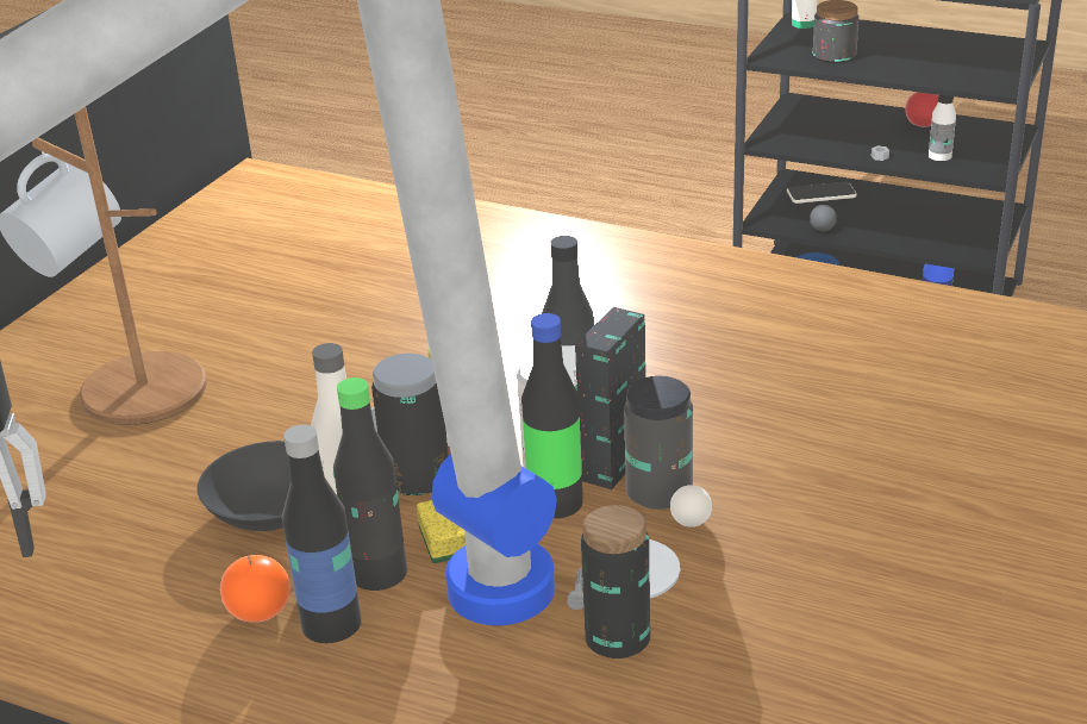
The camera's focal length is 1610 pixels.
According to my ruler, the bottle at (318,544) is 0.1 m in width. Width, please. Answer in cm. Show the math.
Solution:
Real span ~ 10.0 cm (from the question)
There's nothing to calculate: the width is 10.0 cm.
